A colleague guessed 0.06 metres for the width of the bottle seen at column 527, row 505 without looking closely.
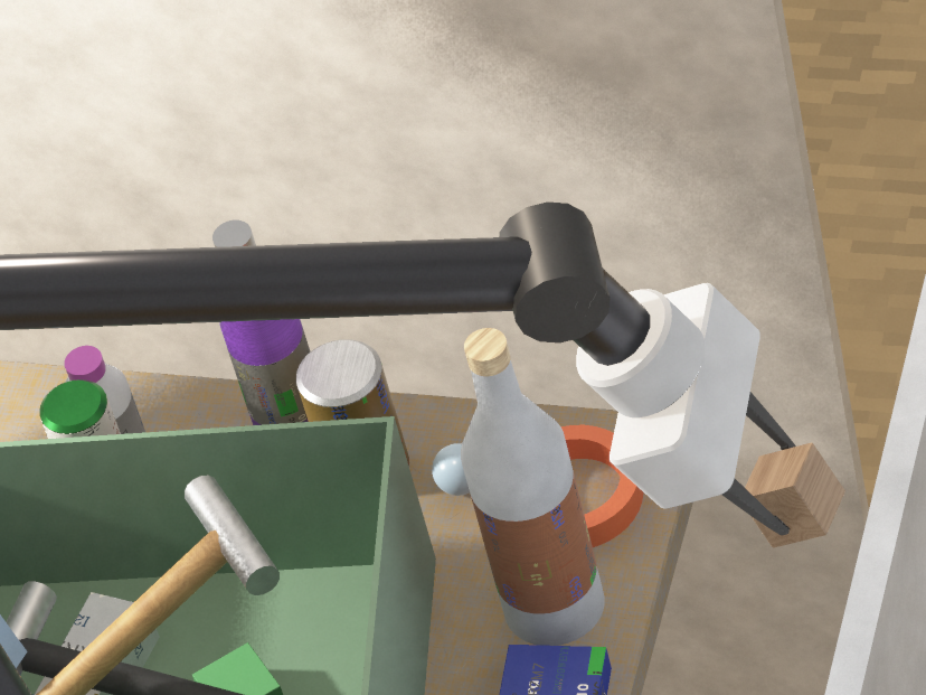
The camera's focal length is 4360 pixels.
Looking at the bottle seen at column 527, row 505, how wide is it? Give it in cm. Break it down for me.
Depth ≈ 311.6 cm
Endpoints: (472, 499), (573, 473)
Apparent span = √((573 − 472)² + (499 − 473)²) = 104 px
Real span = depth × apparent span ÷ focal length = 311.6 × 104 ÷ 4360 = 7.4 cm
